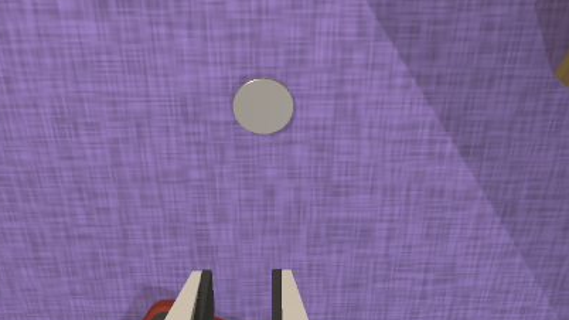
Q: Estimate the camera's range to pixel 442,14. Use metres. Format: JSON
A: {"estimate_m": 0.214}
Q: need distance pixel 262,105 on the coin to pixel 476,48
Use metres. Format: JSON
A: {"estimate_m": 0.088}
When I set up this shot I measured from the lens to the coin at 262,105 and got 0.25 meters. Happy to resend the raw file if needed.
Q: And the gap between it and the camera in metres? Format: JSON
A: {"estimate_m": 0.25}
